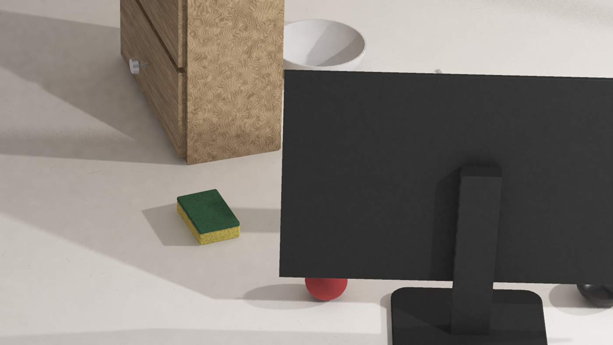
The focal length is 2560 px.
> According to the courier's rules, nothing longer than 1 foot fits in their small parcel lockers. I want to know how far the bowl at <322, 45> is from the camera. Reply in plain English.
The bowl at <322, 45> sits 14.1 feet from the camera.
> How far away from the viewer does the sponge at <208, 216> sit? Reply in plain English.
Measured from the camera, the sponge at <208, 216> is 12.6 feet away.
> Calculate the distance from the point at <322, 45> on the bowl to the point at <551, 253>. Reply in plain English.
In the real scene, the point at <322, 45> on the bowl and the point at <551, 253> are separated by 2.7 feet, point to point.
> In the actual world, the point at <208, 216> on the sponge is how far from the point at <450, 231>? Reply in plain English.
As the crow flies, the point at <208, 216> on the sponge to the point at <450, 231> is 1.4 feet.
